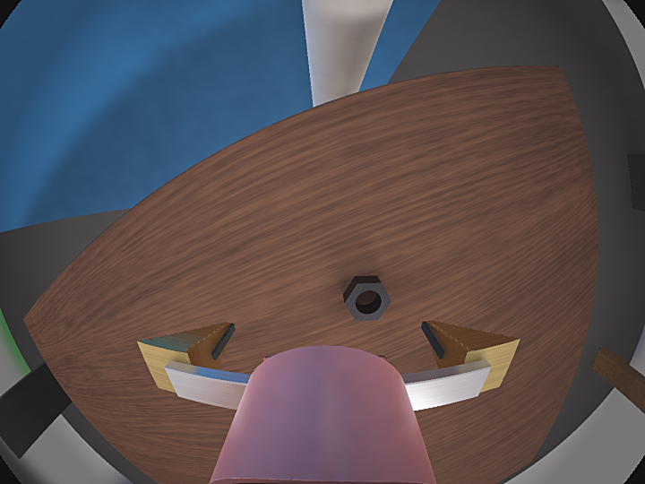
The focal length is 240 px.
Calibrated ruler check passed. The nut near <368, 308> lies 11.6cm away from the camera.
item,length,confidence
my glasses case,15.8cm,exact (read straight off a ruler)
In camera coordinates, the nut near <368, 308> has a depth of 11.6cm.
